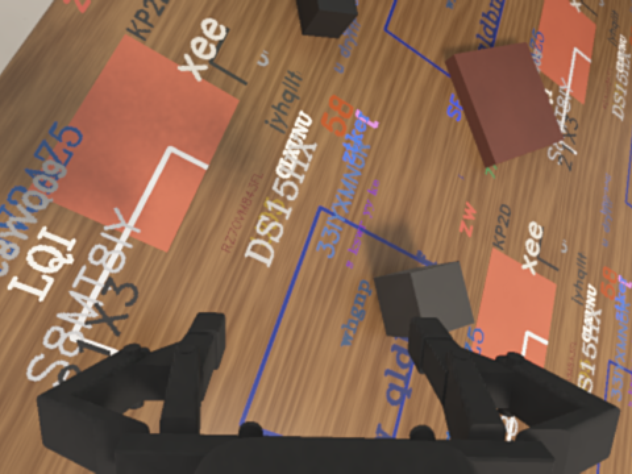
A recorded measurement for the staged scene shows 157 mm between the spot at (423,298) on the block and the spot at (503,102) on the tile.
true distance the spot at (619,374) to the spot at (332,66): 274 mm
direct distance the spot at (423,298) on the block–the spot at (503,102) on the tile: 157 mm
